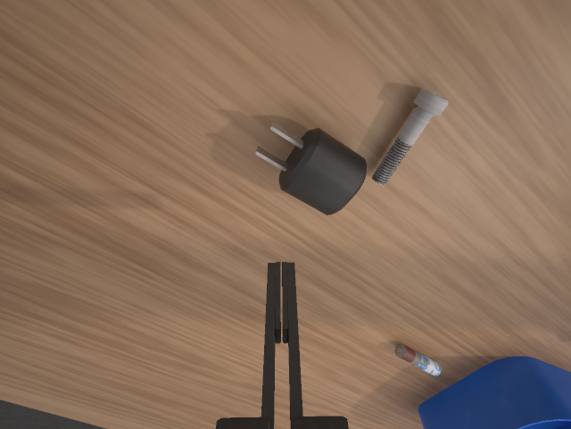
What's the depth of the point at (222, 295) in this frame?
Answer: 0.203 m
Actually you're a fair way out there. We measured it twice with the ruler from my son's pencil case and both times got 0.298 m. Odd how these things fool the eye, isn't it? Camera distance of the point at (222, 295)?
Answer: 0.298 m
